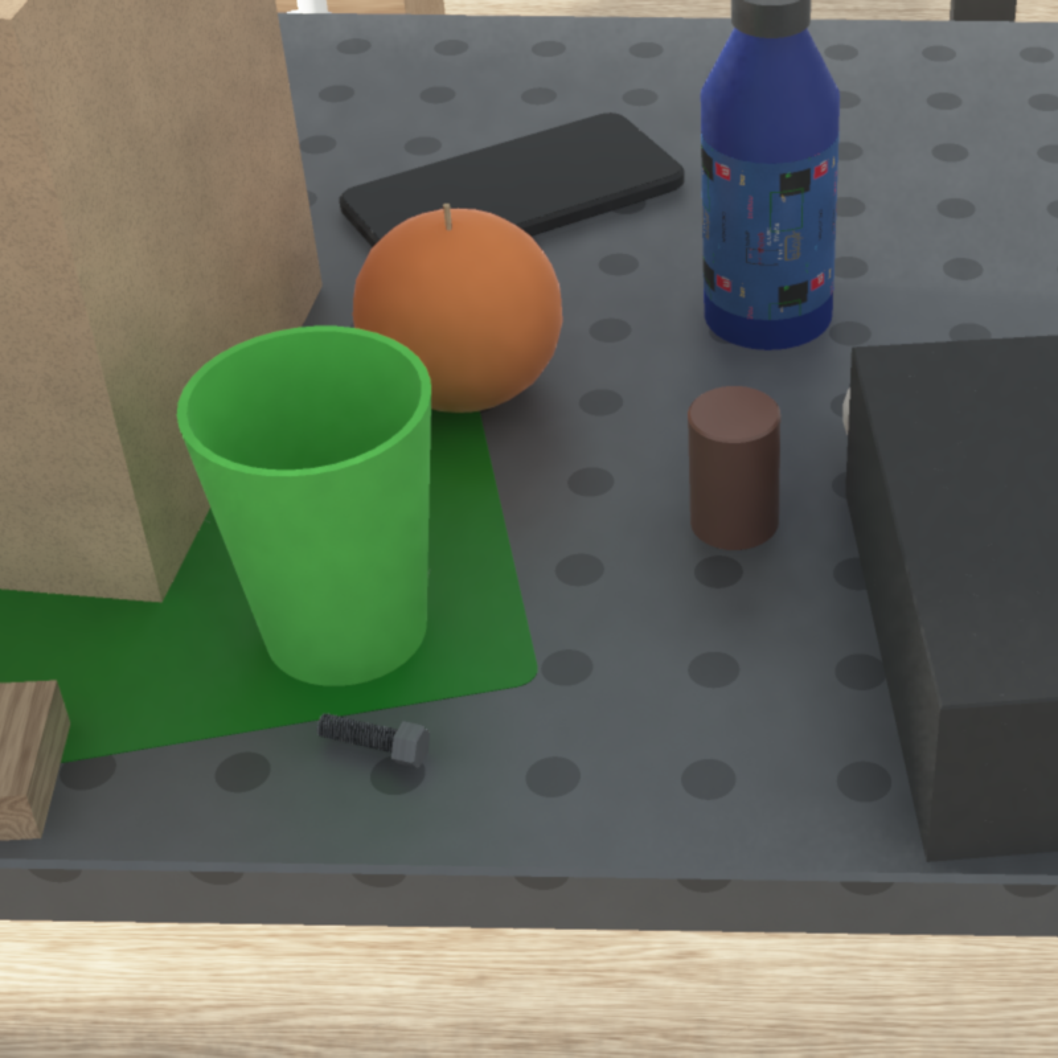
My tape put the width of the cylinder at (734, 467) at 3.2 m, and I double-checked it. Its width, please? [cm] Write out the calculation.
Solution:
3.2 m can't be right, so I'll go by the picture.
Distance from the camera ≈ 70.0 cm
Opposite edges: (689, 468), (779, 468)
Span in pixels = 779 - 689 = 90 px
Focal length ≈ 1990 px
True span = distance from the camera · span in pixels / focal length = 70.0 · 90 / 1990 = 3.2 cm
